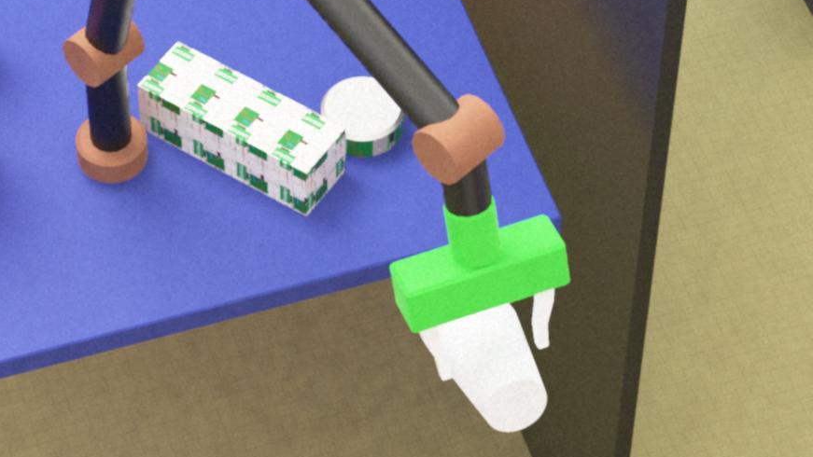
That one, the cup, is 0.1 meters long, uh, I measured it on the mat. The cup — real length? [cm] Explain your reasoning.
Real span ≈ 10.0 cm (given)
No estimate is needed, so the answer is 10.0 cm.
